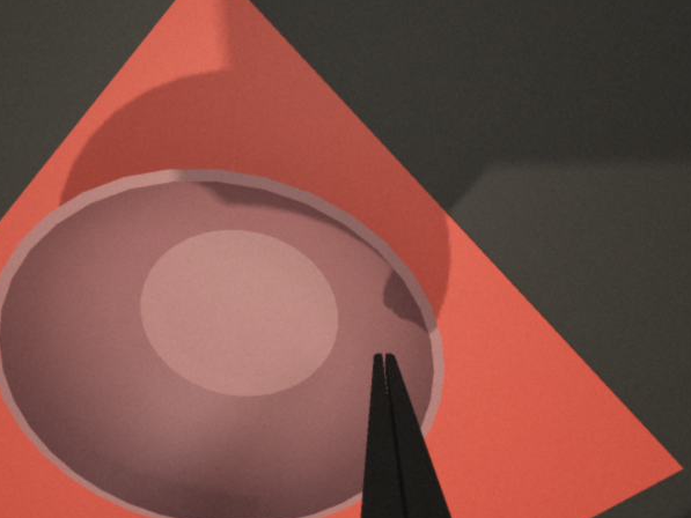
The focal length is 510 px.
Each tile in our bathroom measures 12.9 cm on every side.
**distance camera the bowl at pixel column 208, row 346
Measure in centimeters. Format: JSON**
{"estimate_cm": 18.3}

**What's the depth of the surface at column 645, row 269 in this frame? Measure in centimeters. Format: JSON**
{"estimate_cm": 17.9}

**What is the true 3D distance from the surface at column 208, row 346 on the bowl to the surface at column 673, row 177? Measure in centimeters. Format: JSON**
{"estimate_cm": 16.4}

